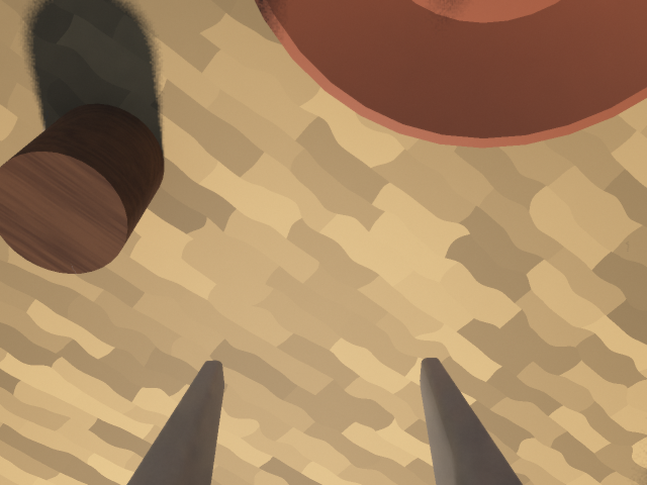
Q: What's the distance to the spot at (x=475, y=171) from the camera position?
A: 8 in.
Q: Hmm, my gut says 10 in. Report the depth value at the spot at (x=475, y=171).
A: 8 in or so.
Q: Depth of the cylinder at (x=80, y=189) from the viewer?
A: 7 in.
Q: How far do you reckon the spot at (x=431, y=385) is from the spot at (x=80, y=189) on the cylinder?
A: approx 4 in
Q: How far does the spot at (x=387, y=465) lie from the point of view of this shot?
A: Around 11 in.
